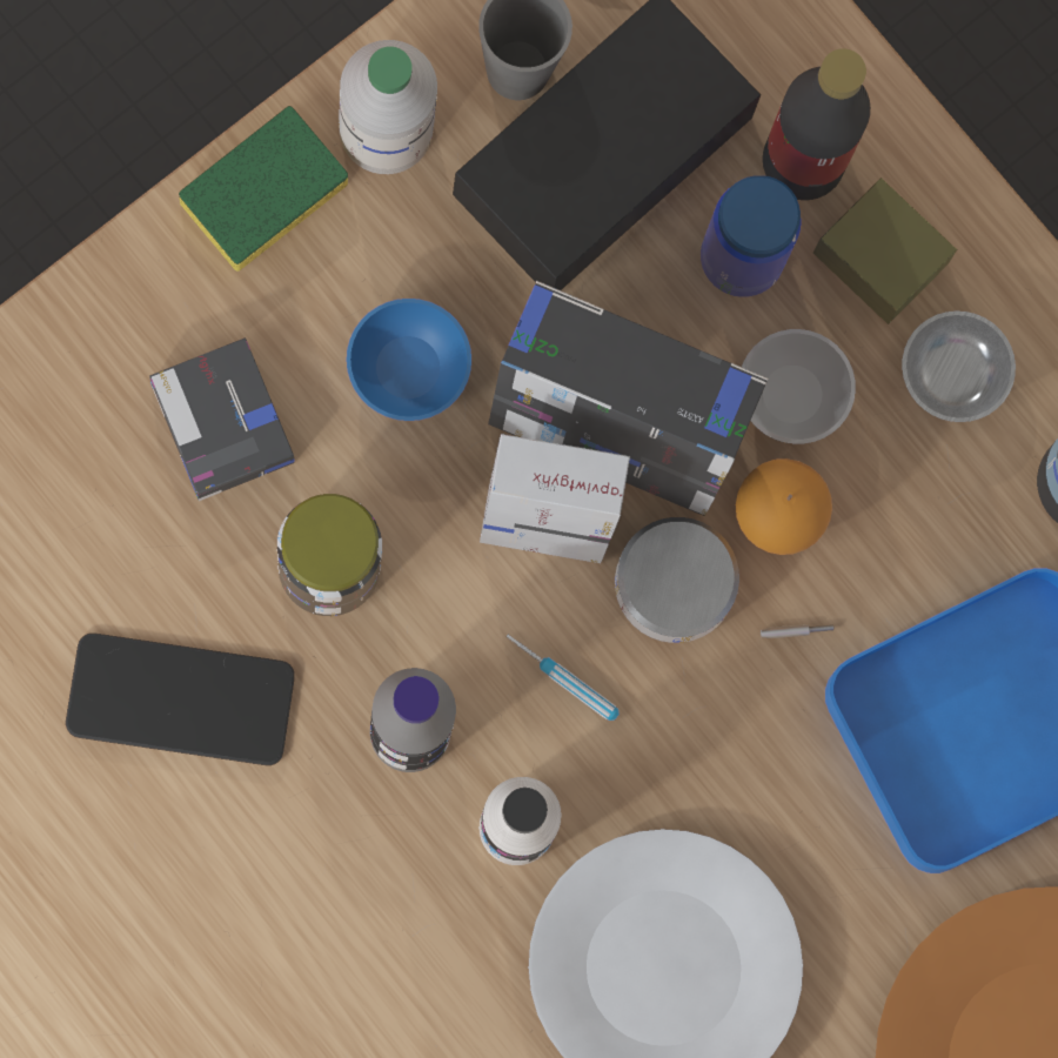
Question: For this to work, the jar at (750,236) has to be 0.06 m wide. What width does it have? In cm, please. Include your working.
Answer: Depth ≈ 293.1 cm
Edges: (712, 218), (790, 253)
Size in pixels = √((790 − 712)² + (253 − 218)²) = 85 px
Focal length ≈ 4280 px
True size = depth × size in pixels / focal length = 293.1 × 85 / 4280 = 5.8 cm
